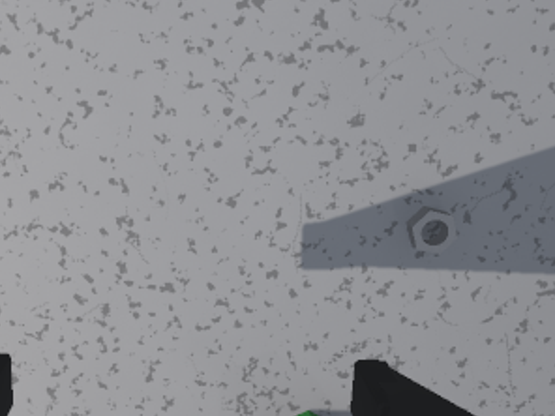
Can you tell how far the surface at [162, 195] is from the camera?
approx. 214 millimeters
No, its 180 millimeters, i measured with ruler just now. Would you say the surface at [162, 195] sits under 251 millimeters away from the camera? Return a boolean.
true
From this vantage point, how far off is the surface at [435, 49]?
approx. 179 millimeters
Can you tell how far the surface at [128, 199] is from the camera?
approx. 179 millimeters
